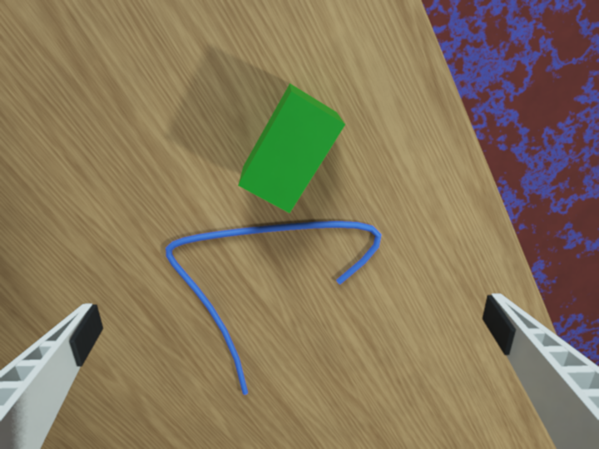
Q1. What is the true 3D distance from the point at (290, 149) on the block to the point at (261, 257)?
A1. 12 cm

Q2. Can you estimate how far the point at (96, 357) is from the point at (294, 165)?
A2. 27.7 cm

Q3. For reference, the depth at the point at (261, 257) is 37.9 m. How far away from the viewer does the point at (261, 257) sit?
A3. Roughly 37.9 cm. The 37.9 m figure must have the wrong number or unit.

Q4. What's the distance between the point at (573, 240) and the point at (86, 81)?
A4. 127.7 cm

